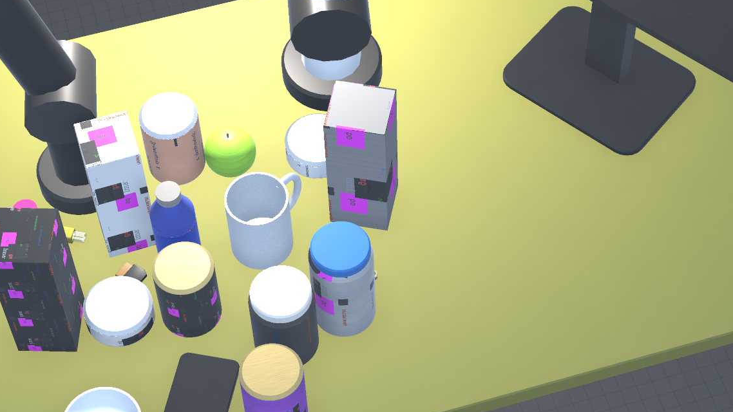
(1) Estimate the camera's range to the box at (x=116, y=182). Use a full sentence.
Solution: The camera sees the box at (x=116, y=182) at a depth of 2.17 m.
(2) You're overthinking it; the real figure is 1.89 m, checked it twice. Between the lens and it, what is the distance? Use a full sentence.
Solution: The range from the camera to the box at (x=116, y=182) is 1.89 m.
